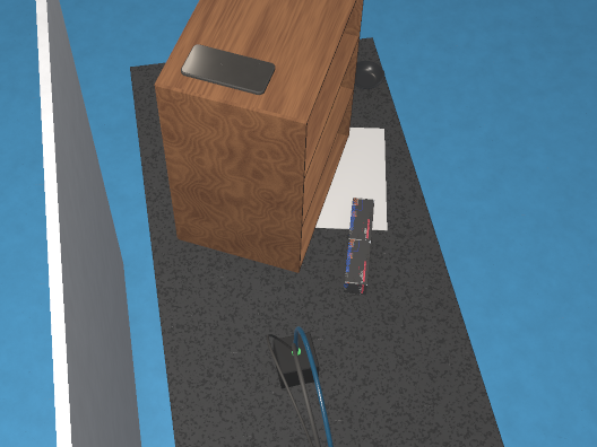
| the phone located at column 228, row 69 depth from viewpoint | 1.6 meters. |
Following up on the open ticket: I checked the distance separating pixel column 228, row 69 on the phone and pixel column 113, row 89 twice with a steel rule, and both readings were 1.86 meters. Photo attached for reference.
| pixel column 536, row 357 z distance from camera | 2.82 meters. |
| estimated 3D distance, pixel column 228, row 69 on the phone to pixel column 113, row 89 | 1.86 meters. |
